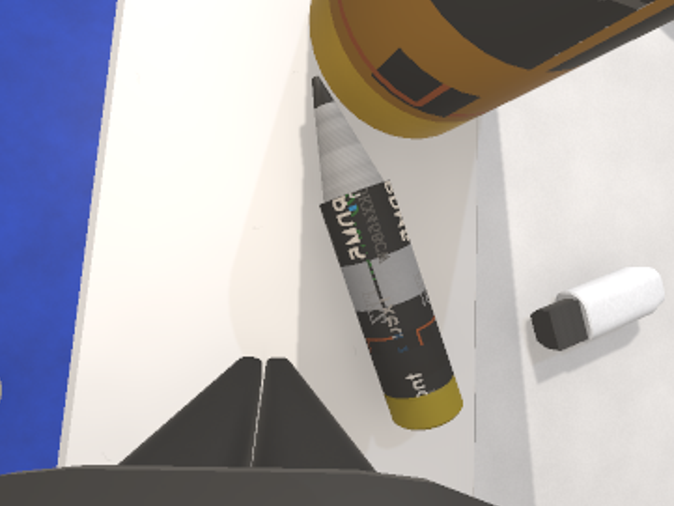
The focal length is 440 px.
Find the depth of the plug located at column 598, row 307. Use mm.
140 mm or so.
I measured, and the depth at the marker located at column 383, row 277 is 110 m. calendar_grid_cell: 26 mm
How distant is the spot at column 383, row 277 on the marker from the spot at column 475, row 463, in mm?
Looks like 70 mm.
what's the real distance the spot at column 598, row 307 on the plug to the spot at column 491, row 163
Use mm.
approx 53 mm
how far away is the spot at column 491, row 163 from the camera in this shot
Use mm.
It's roughly 143 mm from the lens.
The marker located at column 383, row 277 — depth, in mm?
About 107 mm, going by the photo. Is 110 m a typo?
